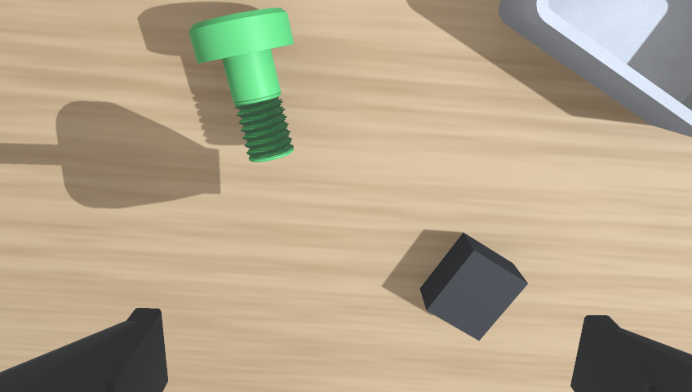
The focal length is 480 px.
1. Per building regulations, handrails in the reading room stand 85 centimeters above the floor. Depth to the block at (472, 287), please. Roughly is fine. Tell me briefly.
Roughly 22 centimeters from the viewpoint.
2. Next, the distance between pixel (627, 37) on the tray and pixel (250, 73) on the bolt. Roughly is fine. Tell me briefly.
Roughly 16 centimeters.
